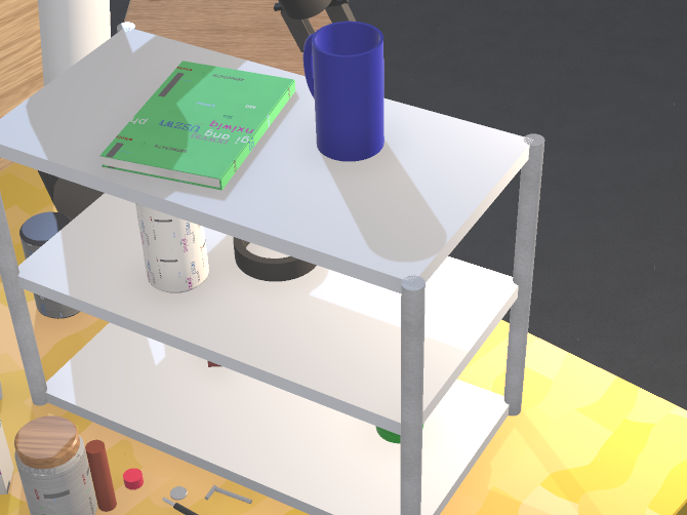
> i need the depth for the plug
144 cm, roughly.
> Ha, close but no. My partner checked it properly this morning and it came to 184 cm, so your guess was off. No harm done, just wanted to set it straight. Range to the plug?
From what you told me, 184 cm.
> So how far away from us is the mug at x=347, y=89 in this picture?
That's 157 cm.
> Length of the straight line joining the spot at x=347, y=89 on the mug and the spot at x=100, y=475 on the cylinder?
It comes to 61 cm.
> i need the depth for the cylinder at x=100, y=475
It's 181 cm away.
